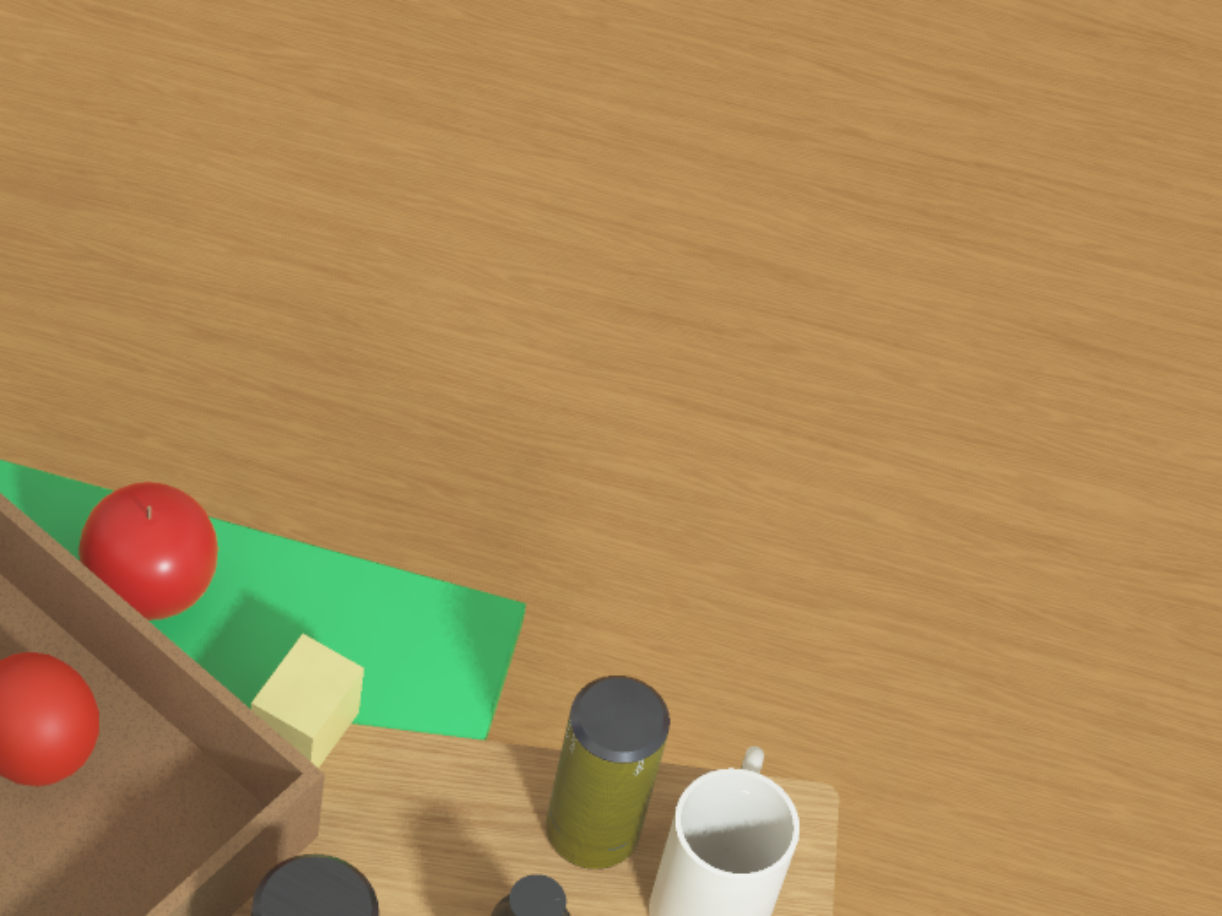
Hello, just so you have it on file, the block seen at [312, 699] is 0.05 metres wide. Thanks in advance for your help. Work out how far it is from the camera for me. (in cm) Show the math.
Actual span ~ 5.0 cm (your figure)
Edge pixels: (275, 669), (349, 724)
Span in pixels = sqrt((349 - 275)**2 + (724 - 669)**2) = 92 px
Focal length ~ 3740 px
Depth = focal length * actual span / span in pixels = 3740 * 5.0 / 92 = 203.3 cm
